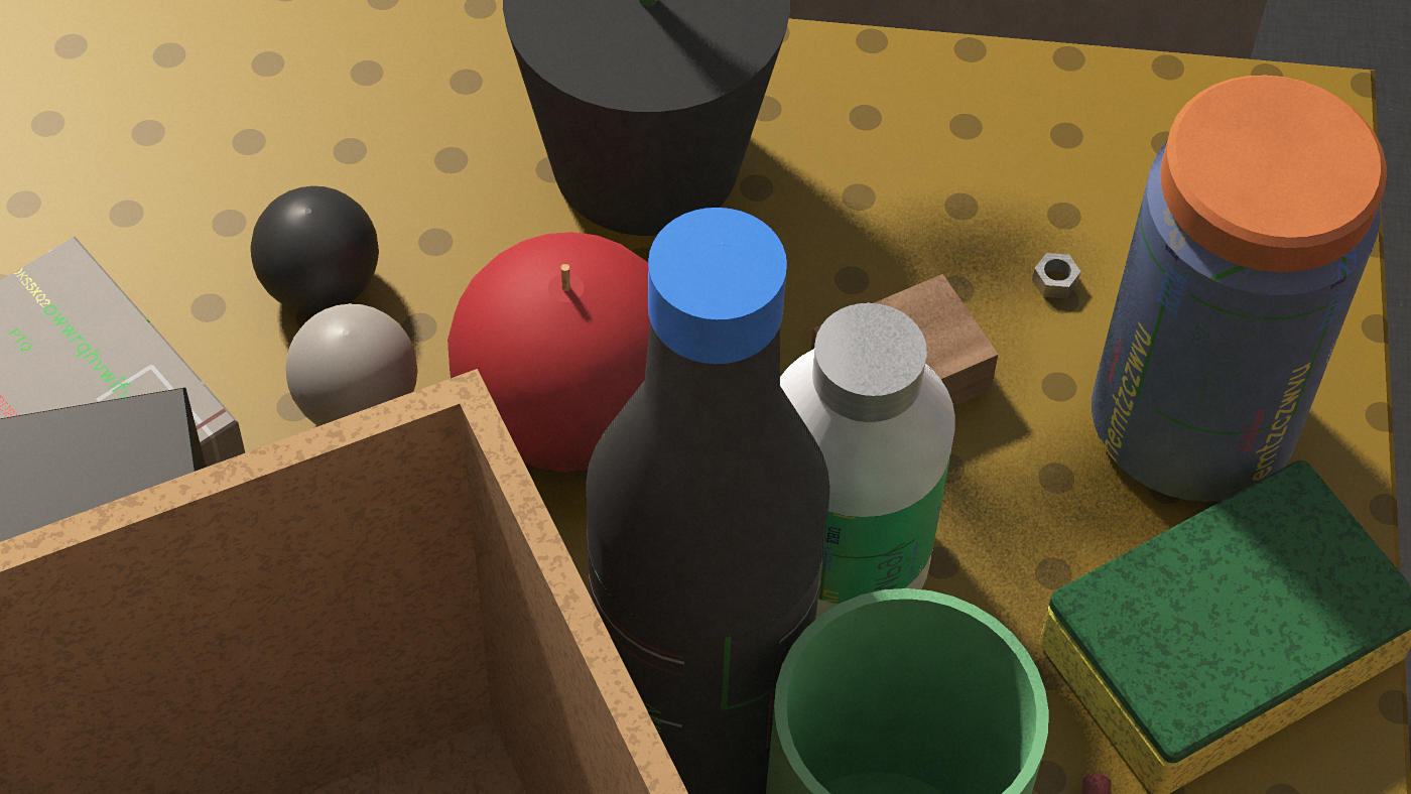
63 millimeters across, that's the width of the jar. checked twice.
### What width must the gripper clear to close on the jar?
63 millimeters

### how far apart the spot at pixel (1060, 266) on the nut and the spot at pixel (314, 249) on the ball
239 millimeters

